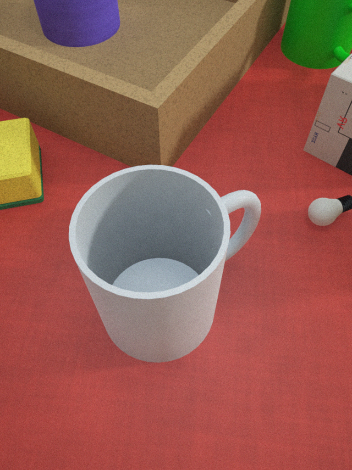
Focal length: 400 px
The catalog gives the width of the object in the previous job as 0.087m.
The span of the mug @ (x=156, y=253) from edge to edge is 0.082m.
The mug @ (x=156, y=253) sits 0.285m from the camera.
